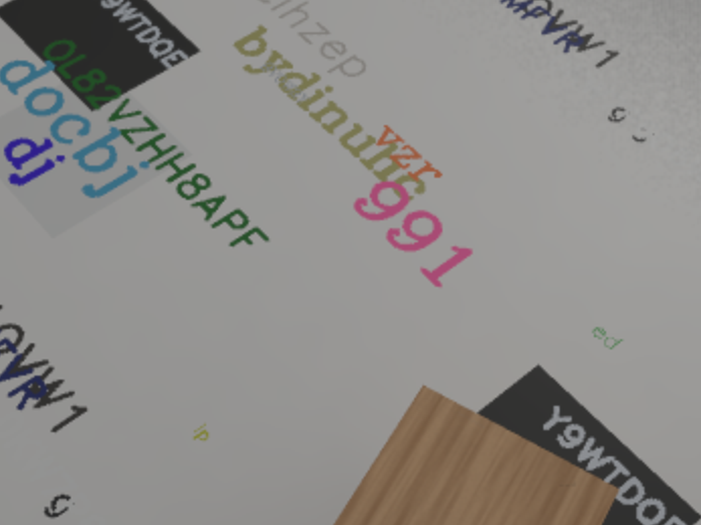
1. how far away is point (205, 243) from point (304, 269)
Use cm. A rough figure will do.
3
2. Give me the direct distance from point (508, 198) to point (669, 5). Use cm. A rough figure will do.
10
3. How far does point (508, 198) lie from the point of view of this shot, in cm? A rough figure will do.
34
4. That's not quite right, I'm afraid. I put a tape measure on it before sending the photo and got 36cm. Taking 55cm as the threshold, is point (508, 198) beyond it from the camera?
no
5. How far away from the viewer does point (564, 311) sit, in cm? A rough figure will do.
34
